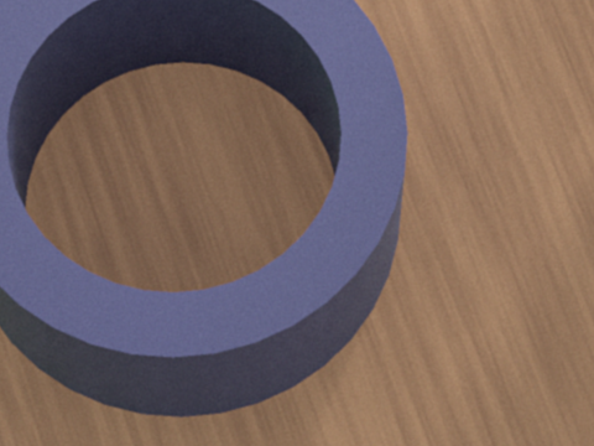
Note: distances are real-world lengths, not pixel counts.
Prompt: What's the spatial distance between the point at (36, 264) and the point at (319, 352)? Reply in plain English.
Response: Between the point at (36, 264) and the point at (319, 352), the distance is 73mm.

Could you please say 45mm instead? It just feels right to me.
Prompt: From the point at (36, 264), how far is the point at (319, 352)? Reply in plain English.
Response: The direct distance between the point at (36, 264) and the point at (319, 352) works out to 73mm.

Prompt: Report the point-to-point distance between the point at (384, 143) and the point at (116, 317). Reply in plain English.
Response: From the point at (384, 143) to the point at (116, 317) it is 73mm.

